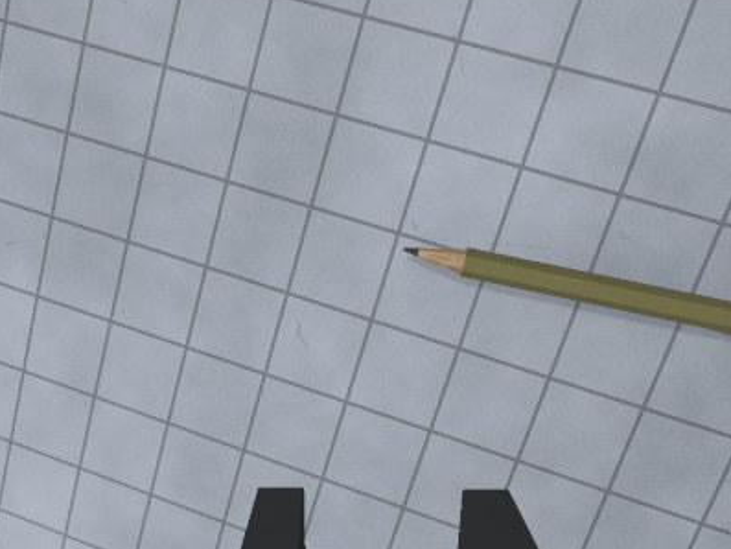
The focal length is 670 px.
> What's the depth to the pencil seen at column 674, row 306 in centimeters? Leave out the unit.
18.9
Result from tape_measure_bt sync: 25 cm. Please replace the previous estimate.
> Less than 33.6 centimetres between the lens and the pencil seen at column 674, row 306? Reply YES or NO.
YES
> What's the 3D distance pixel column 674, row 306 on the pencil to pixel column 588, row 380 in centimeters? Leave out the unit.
4.2
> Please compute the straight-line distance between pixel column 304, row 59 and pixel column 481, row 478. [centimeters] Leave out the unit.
18.2
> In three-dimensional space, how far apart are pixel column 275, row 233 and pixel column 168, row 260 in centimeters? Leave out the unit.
4.9
